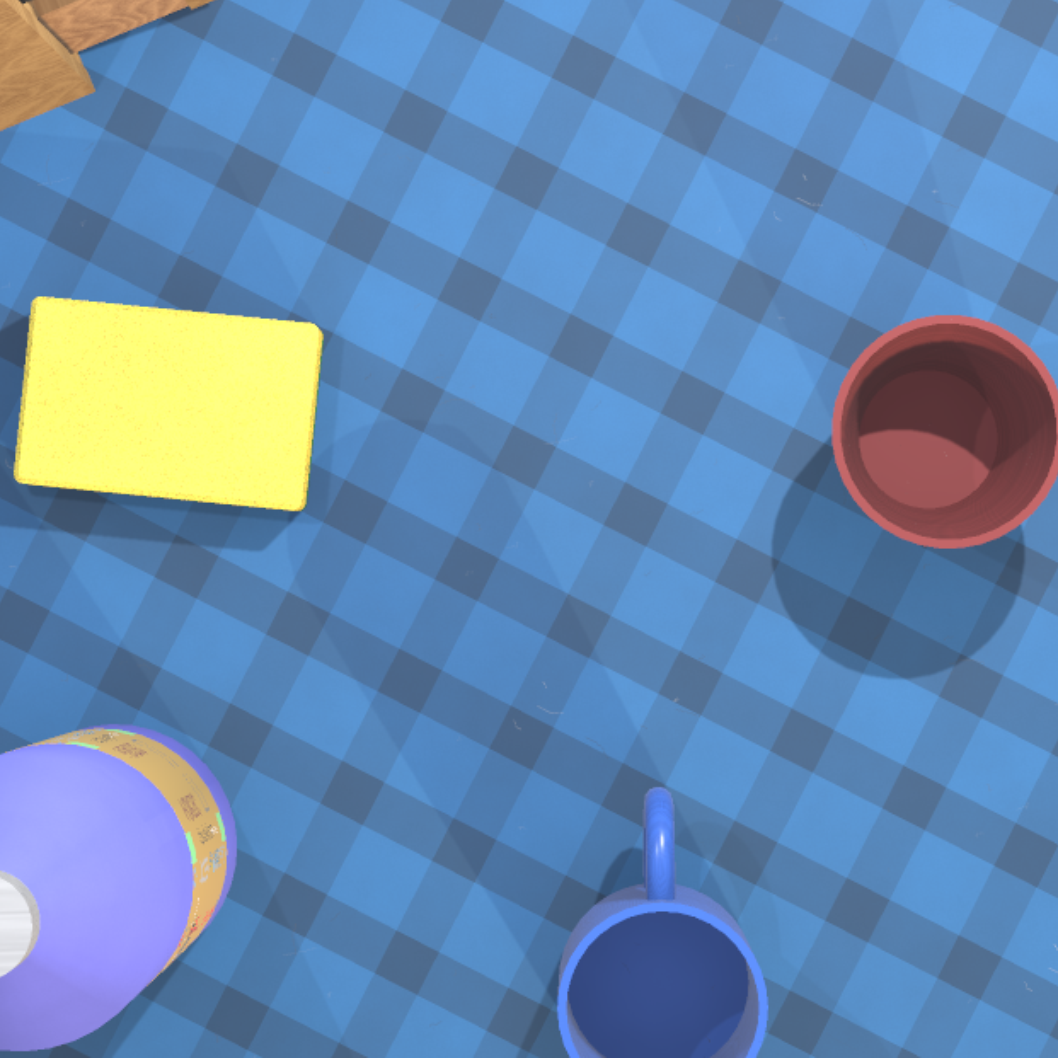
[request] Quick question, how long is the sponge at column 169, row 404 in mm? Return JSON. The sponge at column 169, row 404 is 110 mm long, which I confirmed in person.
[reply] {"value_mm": 110}
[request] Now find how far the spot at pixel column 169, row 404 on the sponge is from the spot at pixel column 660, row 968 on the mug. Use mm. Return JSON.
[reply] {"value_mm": 284}
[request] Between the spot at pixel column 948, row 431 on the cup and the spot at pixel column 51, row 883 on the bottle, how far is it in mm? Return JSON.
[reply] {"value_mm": 447}
